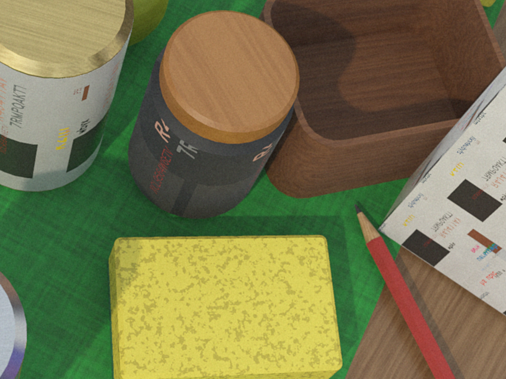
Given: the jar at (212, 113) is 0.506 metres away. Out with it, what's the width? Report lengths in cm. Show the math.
Depth ≈ 50.6 cm, as given
Opposite edges: (145, 92), (280, 137)
Apparent size = √((280 - 145)² + (137 - 92)²) = 142 px
Focal length ≈ 1160 px
Physical size = depth × apparent size / focal length = 50.6 × 142 / 1160 = 6.2 cm
